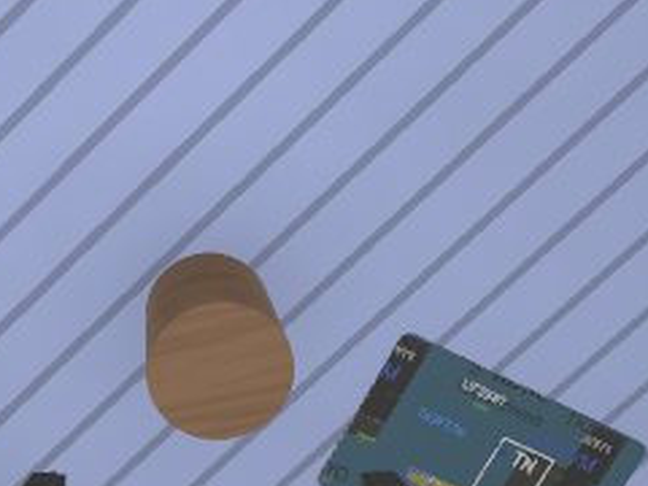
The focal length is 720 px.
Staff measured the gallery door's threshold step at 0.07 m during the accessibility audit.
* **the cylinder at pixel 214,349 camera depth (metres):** 0.168
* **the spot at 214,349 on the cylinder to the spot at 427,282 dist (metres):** 0.072
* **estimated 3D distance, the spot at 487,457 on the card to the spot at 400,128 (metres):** 0.104
